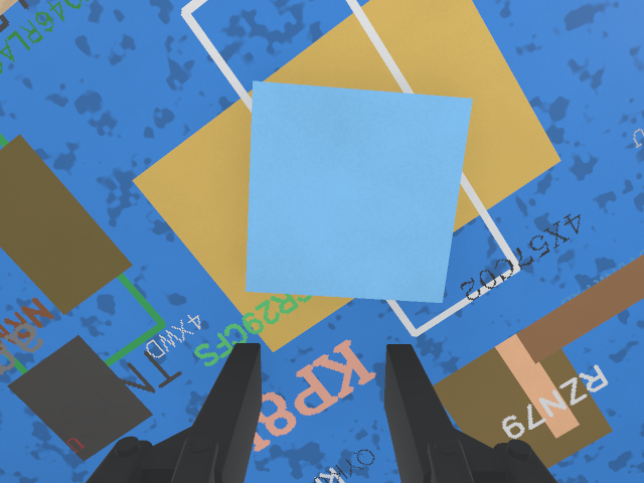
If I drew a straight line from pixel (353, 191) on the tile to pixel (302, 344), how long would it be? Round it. 6 cm
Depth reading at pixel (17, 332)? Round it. 15 cm
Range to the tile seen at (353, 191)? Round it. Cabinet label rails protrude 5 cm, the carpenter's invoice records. 13 cm
